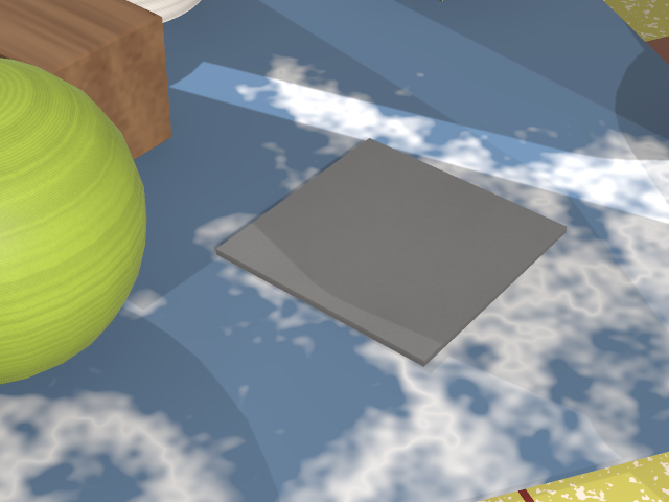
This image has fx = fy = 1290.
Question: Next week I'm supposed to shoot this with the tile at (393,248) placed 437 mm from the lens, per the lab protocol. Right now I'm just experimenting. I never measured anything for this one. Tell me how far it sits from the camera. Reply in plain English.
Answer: 352 mm, roughly.

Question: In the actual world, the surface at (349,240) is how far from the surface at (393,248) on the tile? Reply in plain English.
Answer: About 12 mm, straight-line.

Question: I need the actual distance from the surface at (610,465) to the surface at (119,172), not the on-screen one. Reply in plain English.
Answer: approx 131 mm

